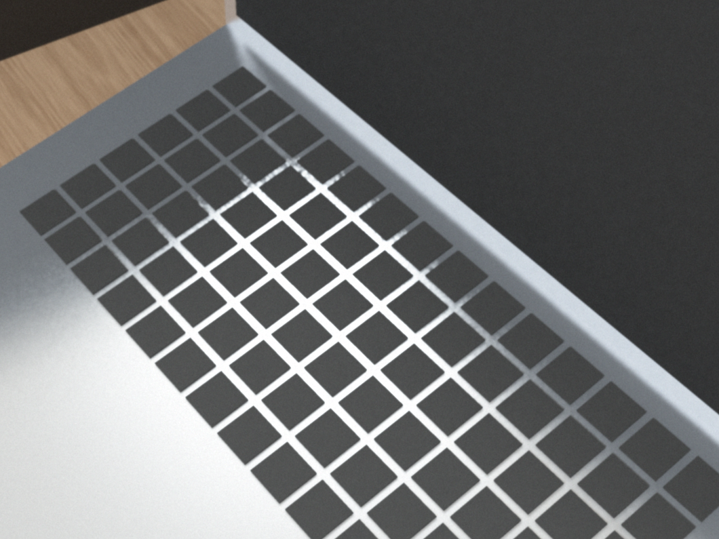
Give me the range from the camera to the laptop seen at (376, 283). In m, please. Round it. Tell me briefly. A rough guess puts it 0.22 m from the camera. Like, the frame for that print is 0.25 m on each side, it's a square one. Roughly 0.46 m.
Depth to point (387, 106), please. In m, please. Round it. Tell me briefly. Estimated at 0.48 m.
